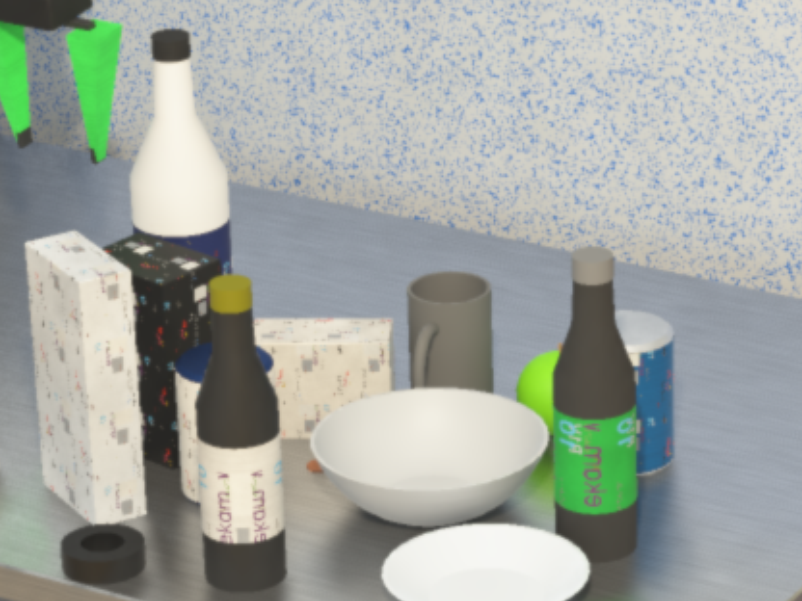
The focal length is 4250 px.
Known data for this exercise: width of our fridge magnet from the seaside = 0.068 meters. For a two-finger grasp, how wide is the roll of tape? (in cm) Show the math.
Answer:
Depth ≈ 309.0 cm
Endpoints: (62, 554), (145, 554)
Apparent span = 145 - 62 = 83 px
True span = depth * apparent span / focal length = 309.0 * 83 / 4250 = 6.0 cm
